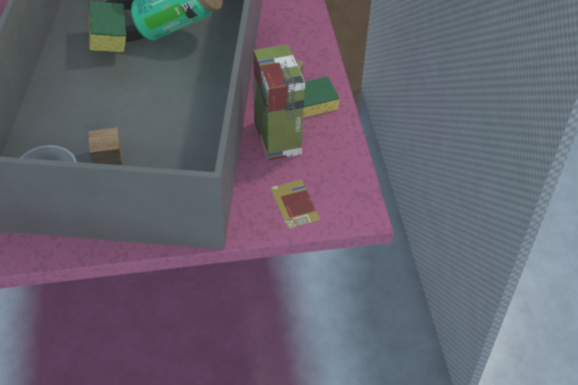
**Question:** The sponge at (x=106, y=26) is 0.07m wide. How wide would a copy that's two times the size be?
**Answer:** 0.14m

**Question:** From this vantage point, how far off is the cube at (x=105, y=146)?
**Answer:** 1.59m

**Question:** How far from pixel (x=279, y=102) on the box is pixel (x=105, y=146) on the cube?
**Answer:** 0.33m

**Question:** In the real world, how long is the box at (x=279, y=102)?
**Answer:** 0.21m

